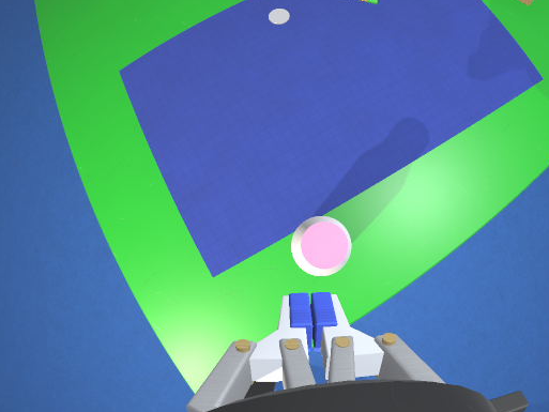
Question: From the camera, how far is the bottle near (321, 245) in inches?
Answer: About 8.1 inches.

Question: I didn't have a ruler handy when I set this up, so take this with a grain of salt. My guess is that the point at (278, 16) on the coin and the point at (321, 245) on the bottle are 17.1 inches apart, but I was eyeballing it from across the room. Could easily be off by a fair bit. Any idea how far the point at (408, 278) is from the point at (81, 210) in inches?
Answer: About 50.5 inches.

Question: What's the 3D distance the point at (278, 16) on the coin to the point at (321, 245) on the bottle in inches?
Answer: About 11.8 inches.

